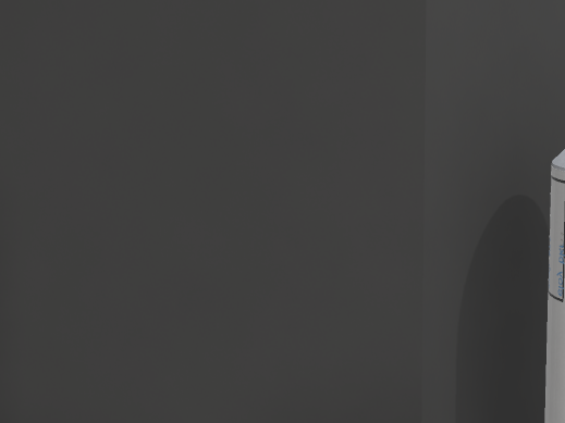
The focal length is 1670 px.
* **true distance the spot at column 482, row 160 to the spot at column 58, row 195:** 5.3 inches.
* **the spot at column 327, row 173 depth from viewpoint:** 18.9 inches.
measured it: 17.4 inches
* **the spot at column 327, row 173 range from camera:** 17.4 inches.
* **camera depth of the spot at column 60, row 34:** 19 inches.
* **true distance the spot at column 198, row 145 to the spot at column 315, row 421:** 3.2 inches.
